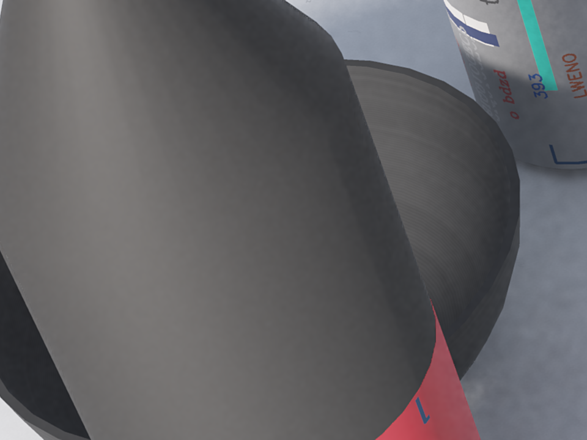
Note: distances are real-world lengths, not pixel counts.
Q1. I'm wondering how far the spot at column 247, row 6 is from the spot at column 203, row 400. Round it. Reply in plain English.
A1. A string stretched from the spot at column 203, row 400 to the spot at column 247, row 6 would measure 9 centimetres.

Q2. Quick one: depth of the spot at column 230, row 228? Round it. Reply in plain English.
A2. The depth at the spot at column 230, row 228 is 62 centimetres.

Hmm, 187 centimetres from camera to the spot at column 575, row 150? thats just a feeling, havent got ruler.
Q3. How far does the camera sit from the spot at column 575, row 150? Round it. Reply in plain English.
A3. The depth of the spot at column 575, row 150 is 95 centimetres.

